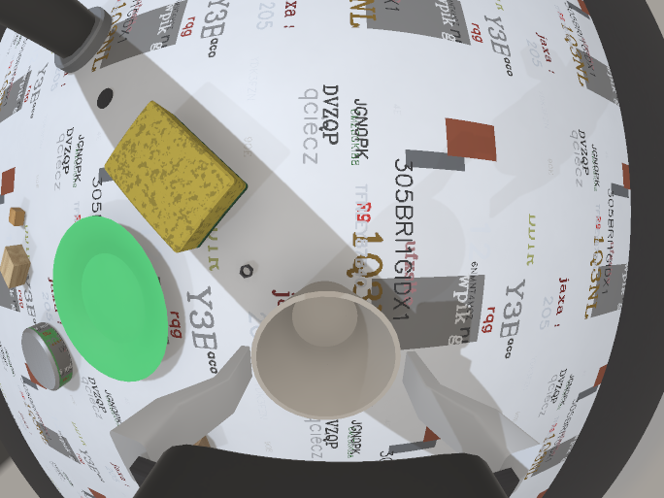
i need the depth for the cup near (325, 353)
0.215 m
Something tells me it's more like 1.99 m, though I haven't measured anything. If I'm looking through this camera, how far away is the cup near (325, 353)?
0.215 m
